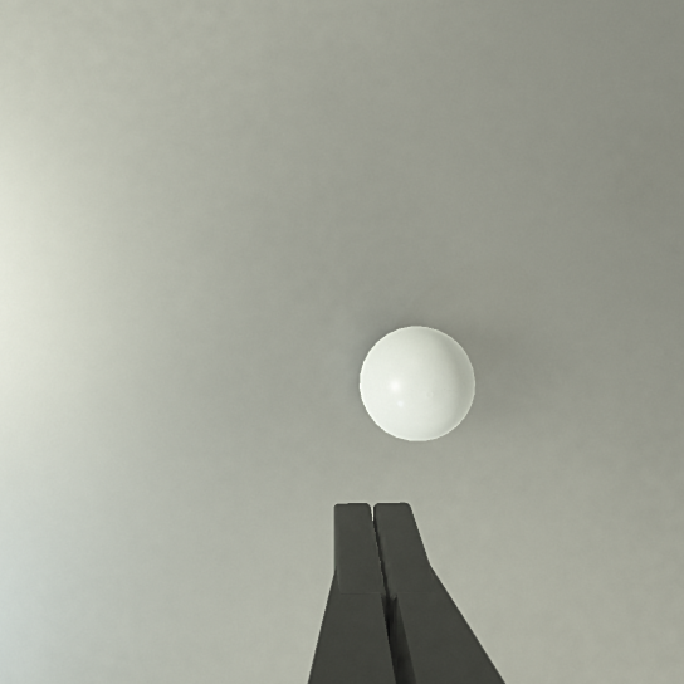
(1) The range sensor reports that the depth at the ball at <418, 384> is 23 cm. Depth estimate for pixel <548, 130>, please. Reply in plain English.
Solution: The camera is 26.9 cm from pixel <548, 130>.
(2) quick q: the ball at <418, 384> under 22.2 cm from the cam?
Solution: No.
